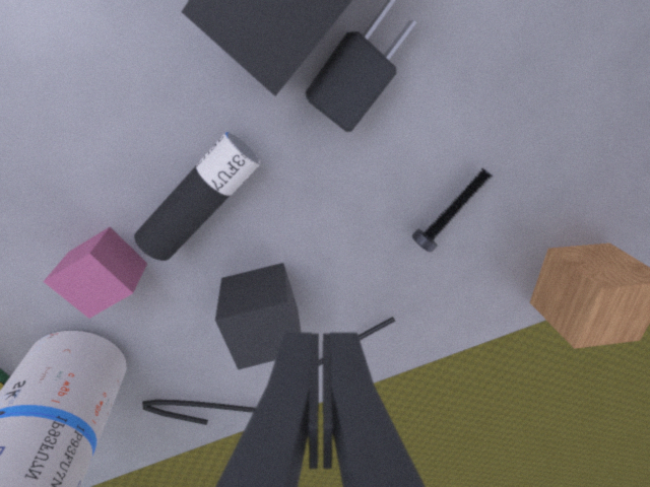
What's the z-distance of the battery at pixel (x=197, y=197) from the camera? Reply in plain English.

The distance from the camera to the battery at pixel (x=197, y=197) is 17.3 cm.

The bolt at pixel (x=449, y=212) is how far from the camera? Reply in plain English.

The bolt at pixel (x=449, y=212) sits 21 cm from the camera.

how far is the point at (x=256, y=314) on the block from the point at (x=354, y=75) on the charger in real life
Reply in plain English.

A straight line from the point at (x=354, y=75) on the charger to the point at (x=256, y=314) on the block would be 12.1 cm long.

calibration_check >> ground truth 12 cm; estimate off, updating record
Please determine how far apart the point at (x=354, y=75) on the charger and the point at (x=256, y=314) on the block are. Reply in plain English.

The distance from the point at (x=354, y=75) on the charger to the point at (x=256, y=314) on the block is 12 cm.

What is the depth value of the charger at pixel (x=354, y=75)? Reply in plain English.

The depth of the charger at pixel (x=354, y=75) is 15.8 cm.

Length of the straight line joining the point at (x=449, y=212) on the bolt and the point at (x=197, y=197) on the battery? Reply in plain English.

A string stretched from the point at (x=449, y=212) on the bolt to the point at (x=197, y=197) on the battery would measure 13.2 cm.

